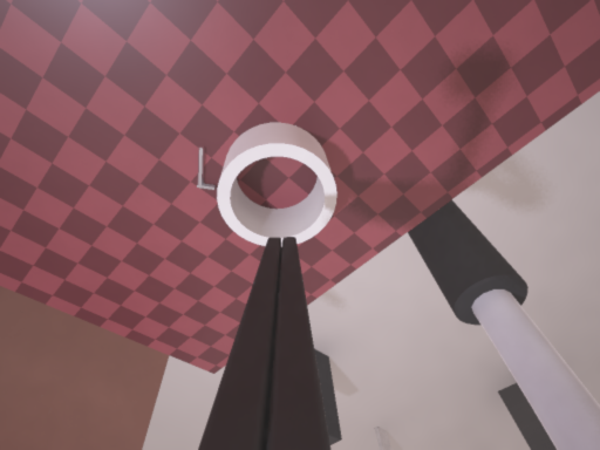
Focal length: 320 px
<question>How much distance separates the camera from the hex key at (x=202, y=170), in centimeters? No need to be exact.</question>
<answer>29 cm.</answer>
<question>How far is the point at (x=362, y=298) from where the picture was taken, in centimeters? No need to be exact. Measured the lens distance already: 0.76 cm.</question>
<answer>I think there's been a mix-up: it looks like 179 cm, not 0.76 cm.</answer>
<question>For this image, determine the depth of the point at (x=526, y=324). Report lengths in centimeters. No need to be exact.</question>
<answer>34 cm.</answer>
